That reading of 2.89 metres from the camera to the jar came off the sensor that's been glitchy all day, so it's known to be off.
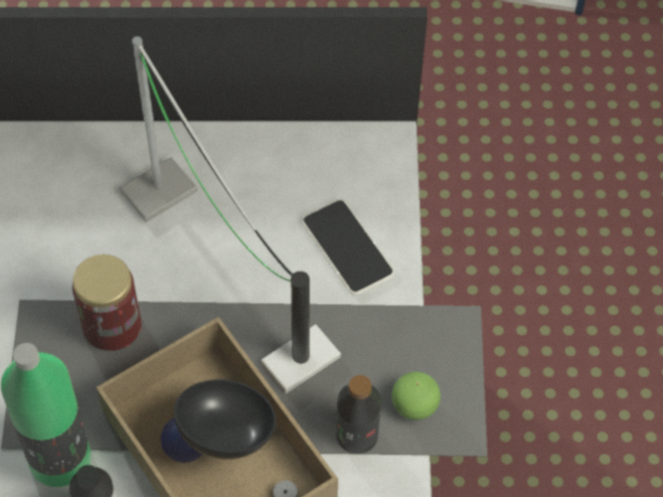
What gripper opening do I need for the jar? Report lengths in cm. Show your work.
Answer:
Distance from the camera ≈ 222.9 cm
Edge pixels: (76, 308), (136, 296)
Size in pixels = √((136 − 76)² + (308 − 296)²) = 61 px
Focal length ≈ 1600 px
Real size = distance from the camera × size in pixels / focal length = 222.9 × 61 / 1600 = 8.5 cm
